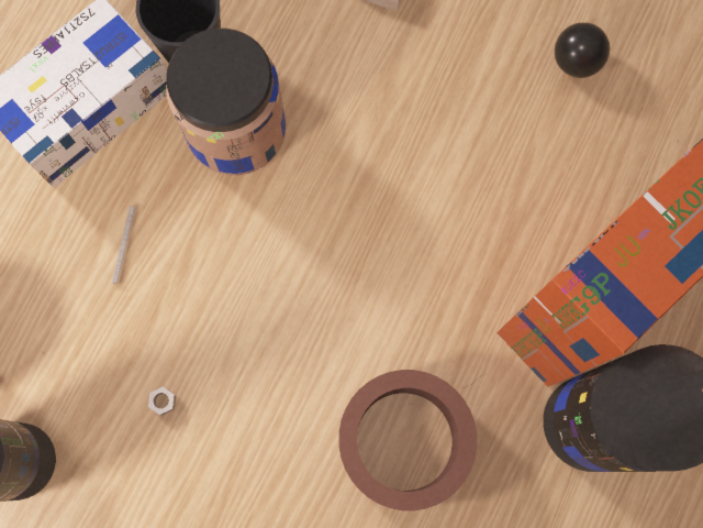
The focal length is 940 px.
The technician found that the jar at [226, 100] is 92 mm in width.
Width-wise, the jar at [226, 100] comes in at 92 mm.
